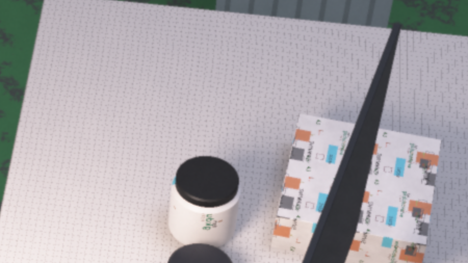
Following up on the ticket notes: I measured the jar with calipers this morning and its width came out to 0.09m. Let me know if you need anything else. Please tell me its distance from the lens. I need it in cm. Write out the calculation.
Physical span = 9.0 cm (given)
Opposite edges: (170, 197), (238, 204)
Span in pixels = sqrt((238 - 170)**2 + (204 - 197)**2) = 68 px
Focal length ~ 1790 px
Depth = focal length * physical span / span in pixels = 1790 * 9.0 / 68 = 236.9 cm
